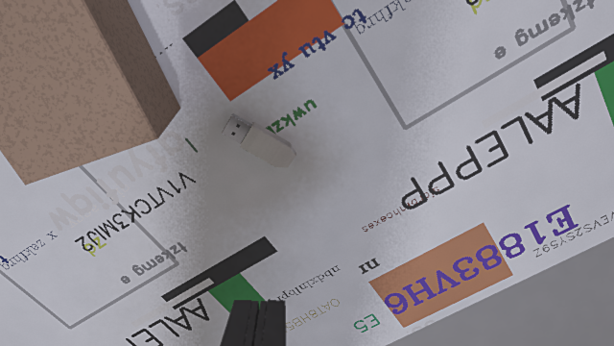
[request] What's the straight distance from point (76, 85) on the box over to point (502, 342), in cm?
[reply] The direct distance between point (76, 85) on the box and point (502, 342) works out to 149.3 cm.
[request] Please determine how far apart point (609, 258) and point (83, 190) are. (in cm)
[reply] The Euclidean distance from point (609, 258) to point (83, 190) measures 140.5 cm.
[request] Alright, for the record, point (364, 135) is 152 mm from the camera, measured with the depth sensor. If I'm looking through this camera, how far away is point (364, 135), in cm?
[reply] The distance from the camera to point (364, 135) is 15.2 cm.
